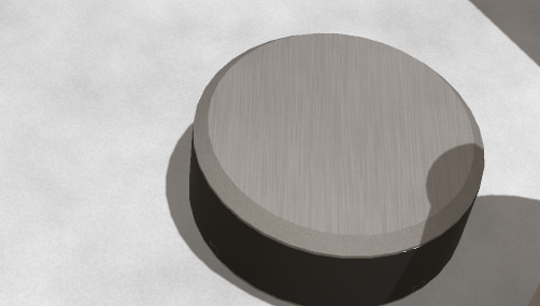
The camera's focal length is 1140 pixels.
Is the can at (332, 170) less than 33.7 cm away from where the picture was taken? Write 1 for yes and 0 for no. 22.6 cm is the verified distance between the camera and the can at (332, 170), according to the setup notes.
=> 1
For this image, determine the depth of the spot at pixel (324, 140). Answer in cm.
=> 23.1 cm
